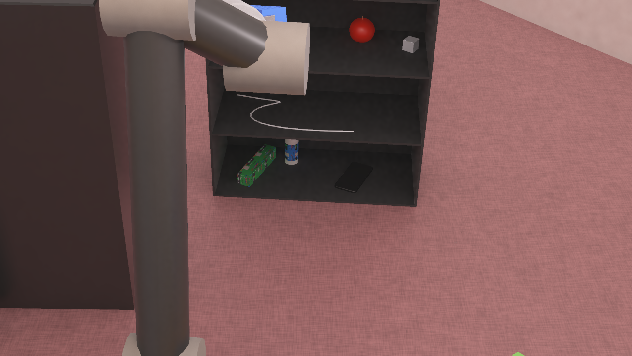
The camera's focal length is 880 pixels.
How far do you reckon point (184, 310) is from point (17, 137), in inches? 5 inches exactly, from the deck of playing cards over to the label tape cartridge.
The distance from point (184, 310) to point (17, 137) is 50.5 inches.

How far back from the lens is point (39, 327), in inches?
The range from the camera to point (39, 327) is 91.9 inches.

